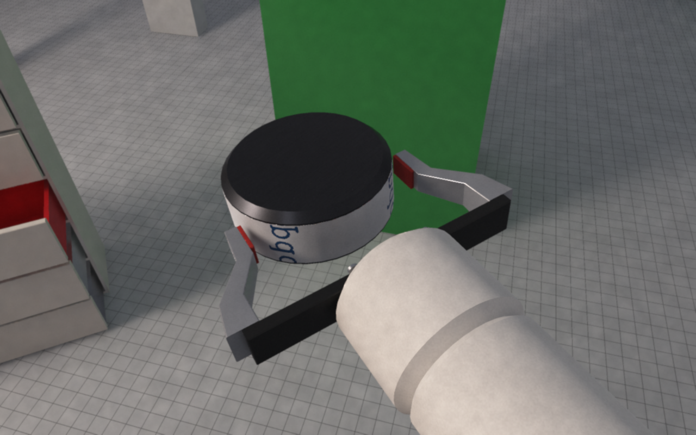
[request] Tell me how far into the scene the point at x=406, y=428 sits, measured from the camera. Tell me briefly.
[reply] Roughly 966 millimeters from the viewpoint.
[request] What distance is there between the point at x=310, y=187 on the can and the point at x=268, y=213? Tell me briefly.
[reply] The distance is about 23 millimeters.
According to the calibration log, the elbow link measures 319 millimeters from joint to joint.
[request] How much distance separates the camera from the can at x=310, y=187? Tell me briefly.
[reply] That's 249 millimeters.
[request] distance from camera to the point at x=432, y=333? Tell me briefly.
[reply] The point at x=432, y=333 sits about 177 millimeters away.
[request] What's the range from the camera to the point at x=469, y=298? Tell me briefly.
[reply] 182 millimeters or so.
